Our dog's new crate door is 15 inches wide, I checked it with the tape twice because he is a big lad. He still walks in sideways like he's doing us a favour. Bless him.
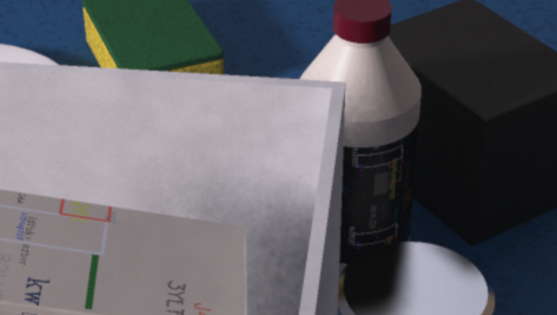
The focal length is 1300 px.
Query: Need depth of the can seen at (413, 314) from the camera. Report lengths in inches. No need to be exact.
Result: 26 inches
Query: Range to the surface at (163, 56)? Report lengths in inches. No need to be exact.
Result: 34 inches
